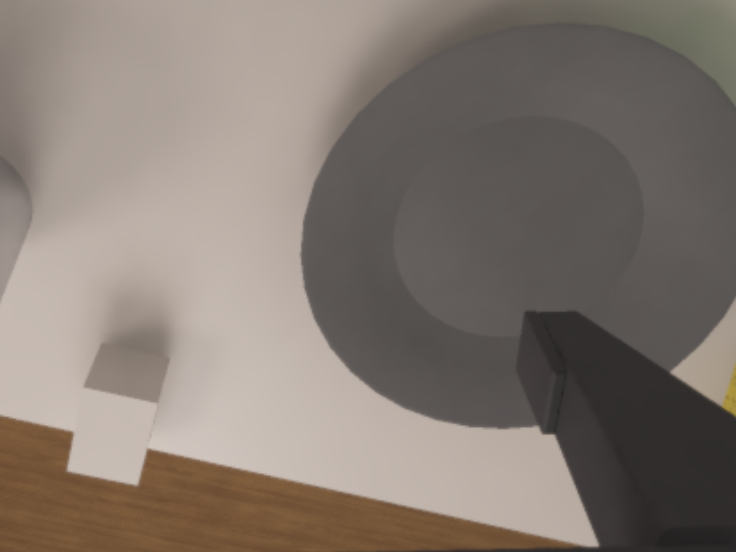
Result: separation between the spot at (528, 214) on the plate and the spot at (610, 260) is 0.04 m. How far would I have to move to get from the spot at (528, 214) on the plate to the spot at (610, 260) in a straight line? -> 0.04 m.
